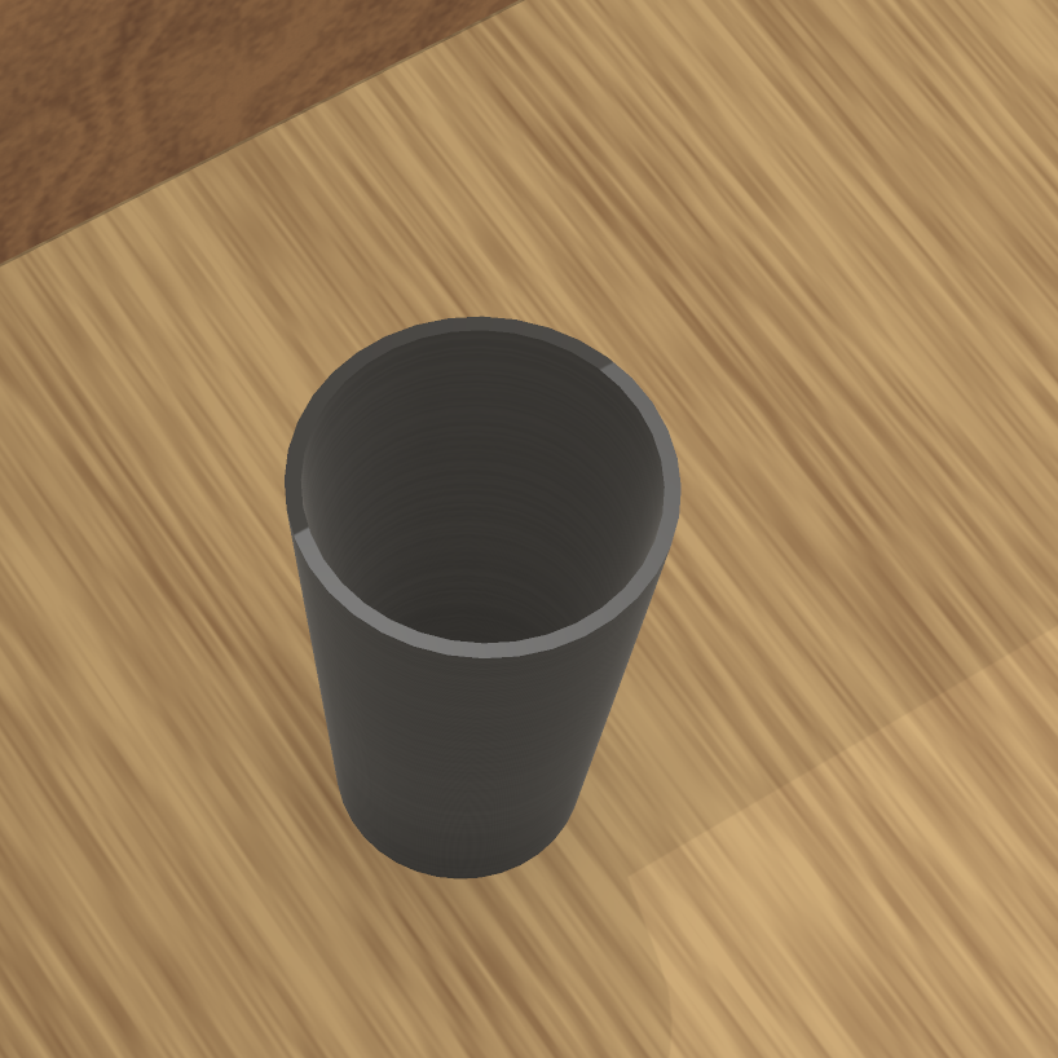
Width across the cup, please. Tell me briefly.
Just about 0.068 metres.
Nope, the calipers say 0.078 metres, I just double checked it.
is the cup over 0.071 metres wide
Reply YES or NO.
YES
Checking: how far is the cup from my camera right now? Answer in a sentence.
The depth is 0.935 metres.
